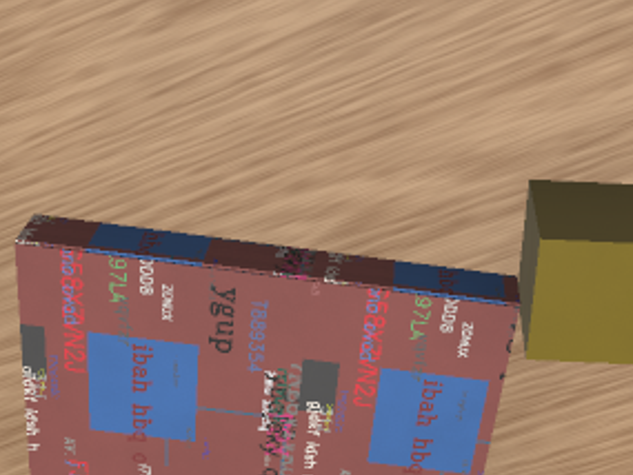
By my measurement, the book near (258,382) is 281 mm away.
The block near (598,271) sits 237 mm from the camera.
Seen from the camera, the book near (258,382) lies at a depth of 281 mm.
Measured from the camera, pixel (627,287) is 238 mm away.
